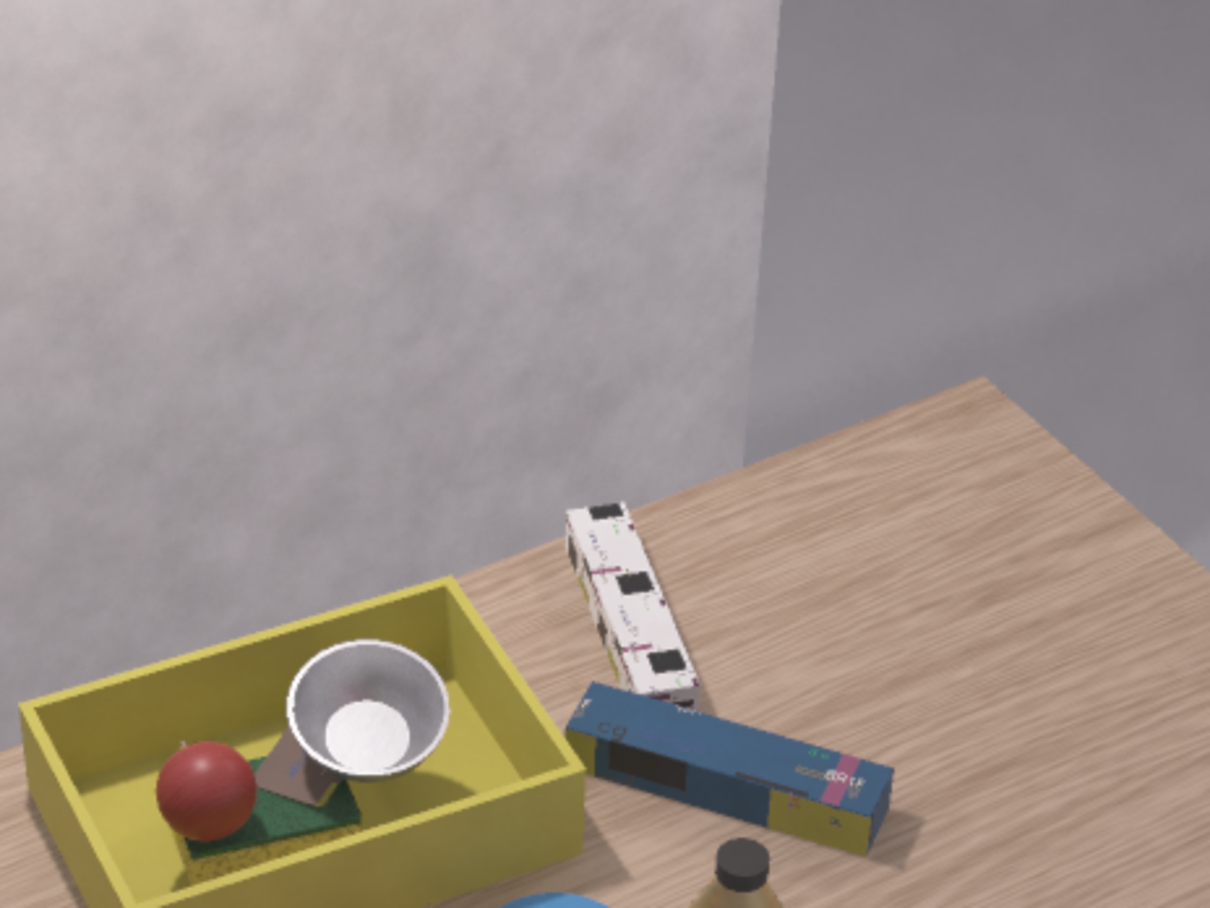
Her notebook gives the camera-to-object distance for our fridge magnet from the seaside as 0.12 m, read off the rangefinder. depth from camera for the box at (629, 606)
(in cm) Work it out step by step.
Physical span ≈ 4.8 cm
Edges: (597, 626), (662, 599)
Apparent span = √((662 − 597)² + (626 − 599)²) = 70 px
Focal length ≈ 3280 px
Distance = focal length × physical span ÷ apparent span = 3280 × 4.8 ÷ 70 = 224.9 cm
